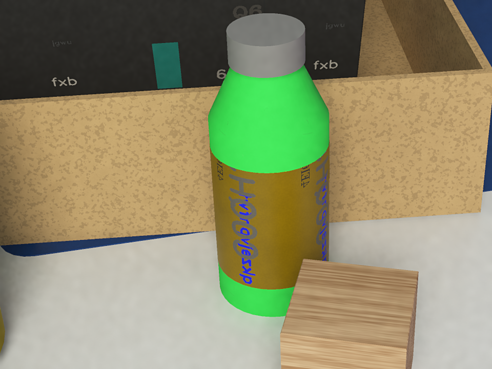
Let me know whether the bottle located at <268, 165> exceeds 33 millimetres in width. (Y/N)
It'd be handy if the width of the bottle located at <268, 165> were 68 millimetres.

Y.

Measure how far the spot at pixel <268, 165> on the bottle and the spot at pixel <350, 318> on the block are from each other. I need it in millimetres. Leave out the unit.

68

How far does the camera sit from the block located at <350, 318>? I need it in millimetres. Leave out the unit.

363

